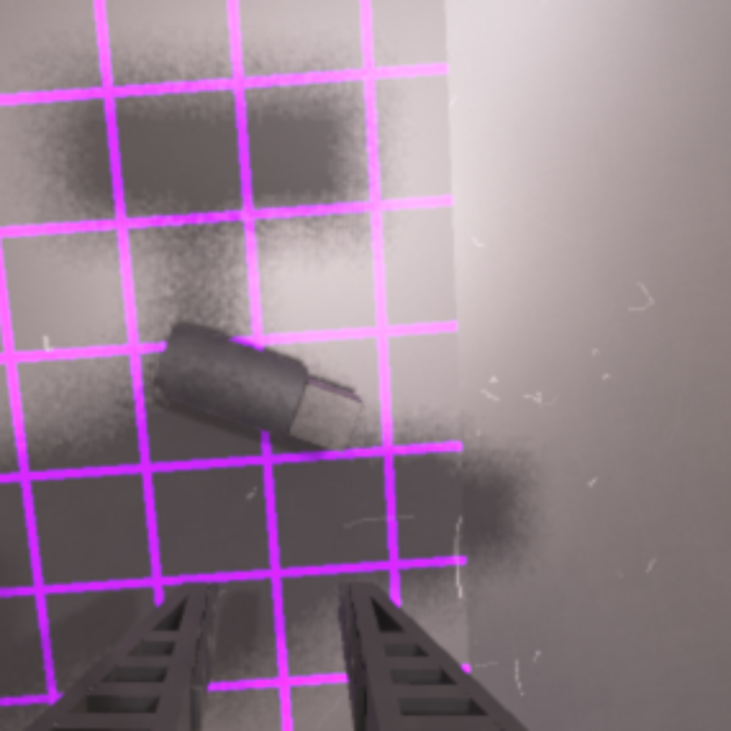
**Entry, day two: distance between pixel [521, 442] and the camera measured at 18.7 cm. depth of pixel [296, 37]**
around 16.3 cm

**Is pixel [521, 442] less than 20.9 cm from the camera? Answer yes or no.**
yes

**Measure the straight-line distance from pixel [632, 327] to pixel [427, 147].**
around 5.9 cm

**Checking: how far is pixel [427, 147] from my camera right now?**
around 17 cm

